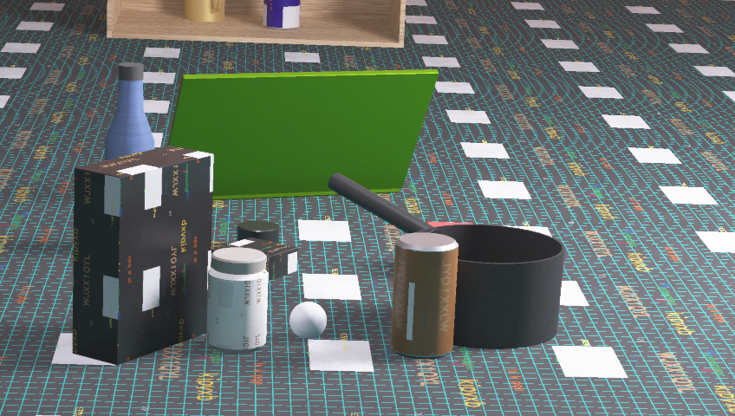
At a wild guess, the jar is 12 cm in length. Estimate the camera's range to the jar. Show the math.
Actual size ≈ 10.9 cm
Edges: (235, 353), (239, 248)
Apparent size = √((239 - 235)² + (353 - 248)²) = 105 px
Focal length ≈ 2130 px
Depth = focal length × actual size / apparent size = 2130 × 10.9 / 105 = 221.1 cm
